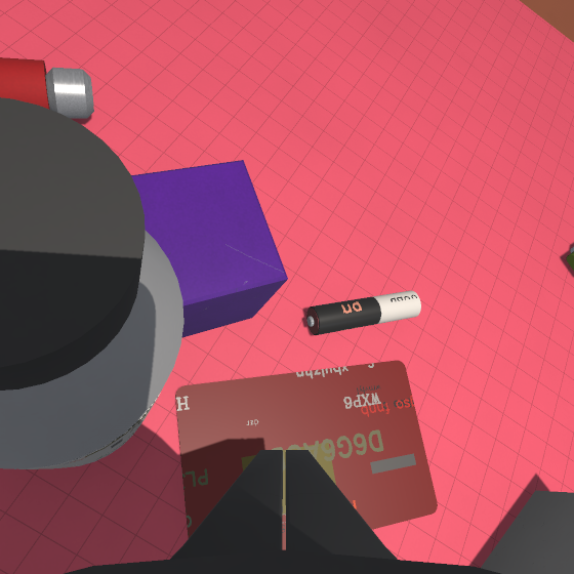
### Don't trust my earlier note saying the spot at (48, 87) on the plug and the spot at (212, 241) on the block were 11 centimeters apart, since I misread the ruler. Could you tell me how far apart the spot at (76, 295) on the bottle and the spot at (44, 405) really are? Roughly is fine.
2 centimeters.

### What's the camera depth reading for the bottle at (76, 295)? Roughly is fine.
5 centimeters.

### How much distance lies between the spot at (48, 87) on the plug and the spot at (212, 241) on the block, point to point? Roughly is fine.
8 centimeters.

